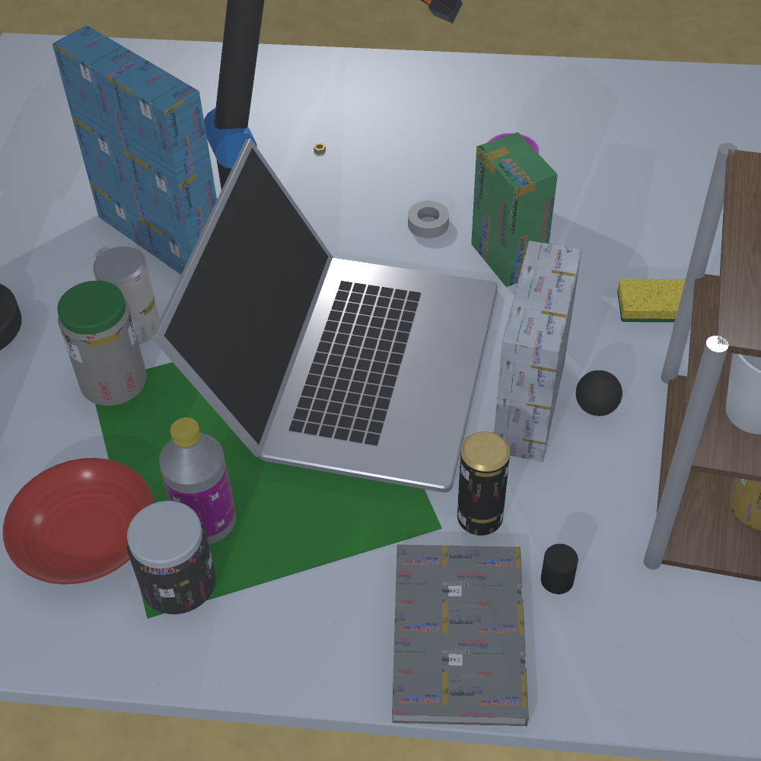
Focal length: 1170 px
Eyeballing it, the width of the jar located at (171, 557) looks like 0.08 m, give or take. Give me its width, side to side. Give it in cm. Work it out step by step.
Depth: about 123.2 cm
Edges: (134, 569), (208, 545)
Size in the image = sqrt((208 - 134)^2 + (569 - 545)^2) = 78 px
Real size = depth * size in the image / focal length = 123.2 * 78 / 1170 = 8.2 cm
